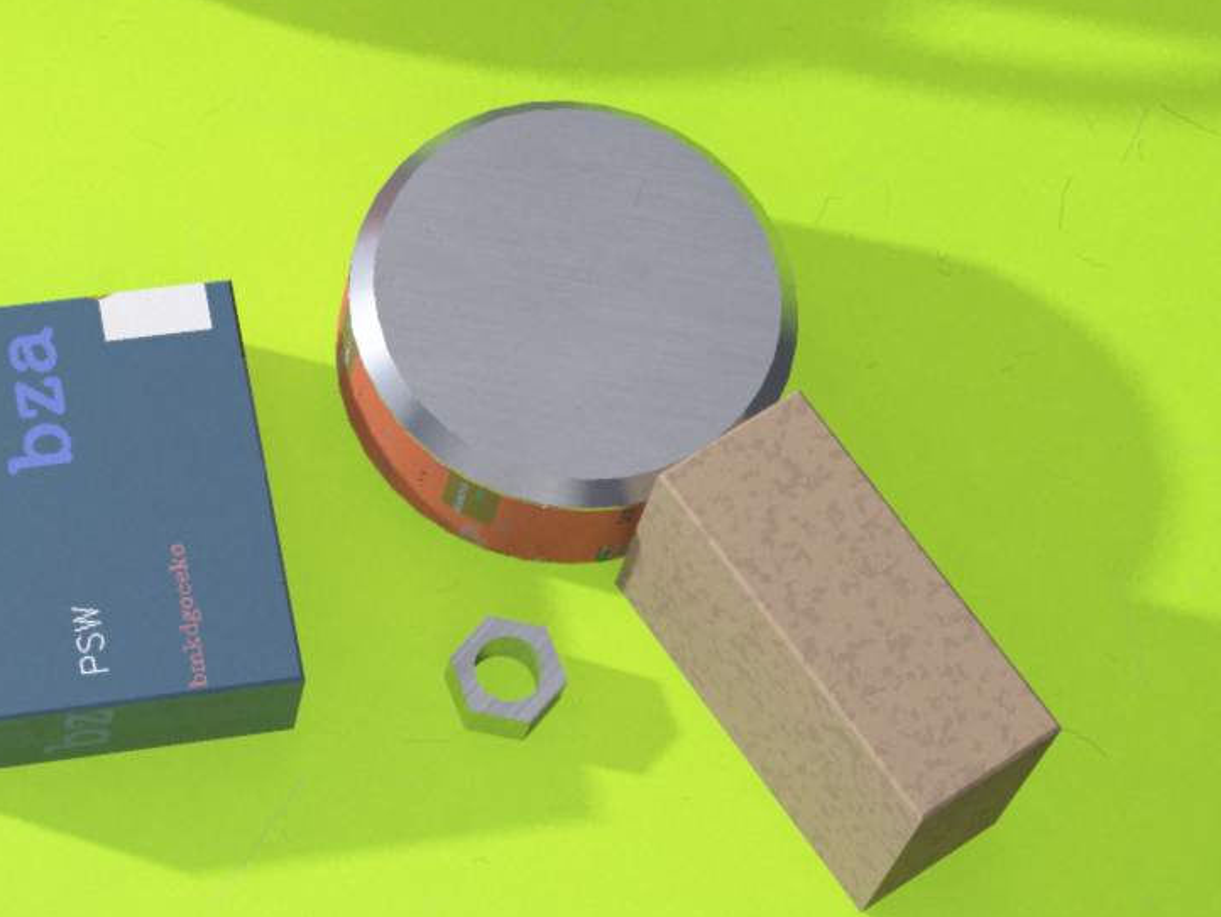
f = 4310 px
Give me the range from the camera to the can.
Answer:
0.8 meters.
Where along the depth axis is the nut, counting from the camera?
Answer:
0.803 meters.
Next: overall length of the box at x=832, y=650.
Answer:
0.089 meters.
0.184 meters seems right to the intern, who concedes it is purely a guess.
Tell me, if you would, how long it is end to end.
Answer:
0.089 meters.
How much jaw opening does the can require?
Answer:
0.088 meters.
